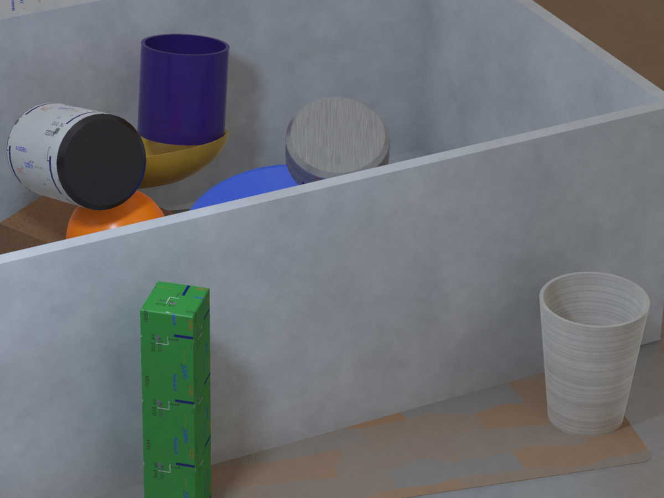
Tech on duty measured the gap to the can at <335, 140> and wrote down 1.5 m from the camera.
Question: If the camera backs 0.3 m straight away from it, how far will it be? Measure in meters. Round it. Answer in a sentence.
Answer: Going by the figure you gave, it's 1.8 m.

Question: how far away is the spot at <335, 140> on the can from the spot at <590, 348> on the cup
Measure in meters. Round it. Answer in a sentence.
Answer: I get 0.2 m.

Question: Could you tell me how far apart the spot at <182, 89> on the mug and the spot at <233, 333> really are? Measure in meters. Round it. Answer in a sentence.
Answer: It comes to 0.2 m.

